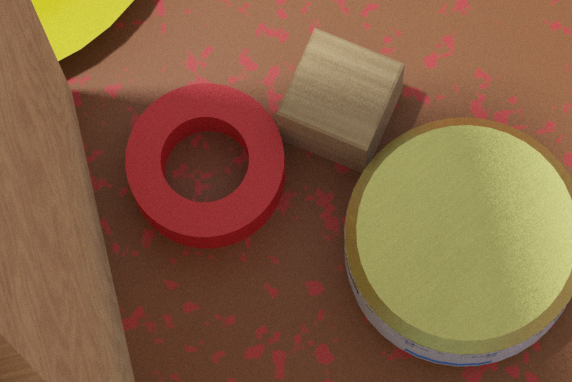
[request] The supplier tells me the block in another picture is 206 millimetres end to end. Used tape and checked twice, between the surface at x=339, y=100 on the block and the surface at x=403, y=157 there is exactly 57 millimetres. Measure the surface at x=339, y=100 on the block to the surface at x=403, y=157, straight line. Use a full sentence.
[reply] Between the surface at x=339, y=100 on the block and the surface at x=403, y=157, the distance is 57 millimetres.
